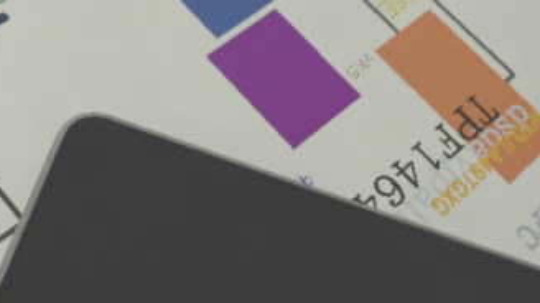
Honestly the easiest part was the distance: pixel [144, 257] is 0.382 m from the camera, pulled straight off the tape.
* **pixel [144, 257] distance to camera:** 0.382 m
